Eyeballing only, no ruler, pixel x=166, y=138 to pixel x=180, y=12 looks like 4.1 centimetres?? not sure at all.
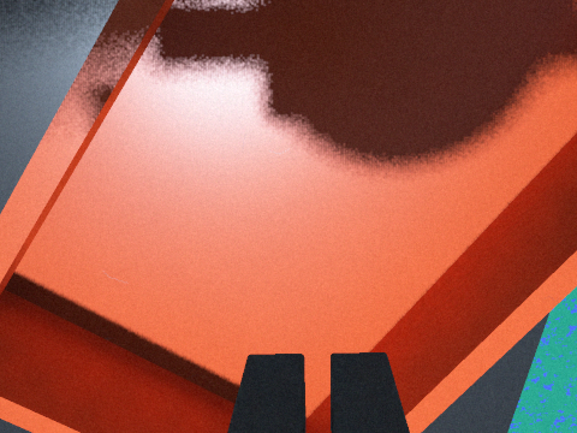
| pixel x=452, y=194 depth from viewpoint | 18.2 centimetres |
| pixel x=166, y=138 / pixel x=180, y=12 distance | 3.2 centimetres |
